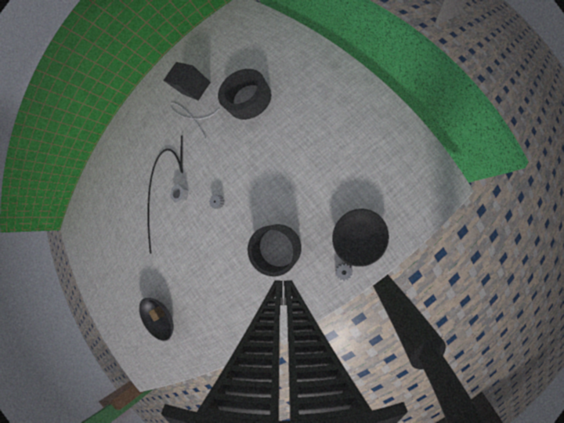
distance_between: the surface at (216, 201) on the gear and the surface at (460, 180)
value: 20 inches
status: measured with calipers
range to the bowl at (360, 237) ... 14.6 inches
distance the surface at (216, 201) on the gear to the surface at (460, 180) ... 20 inches
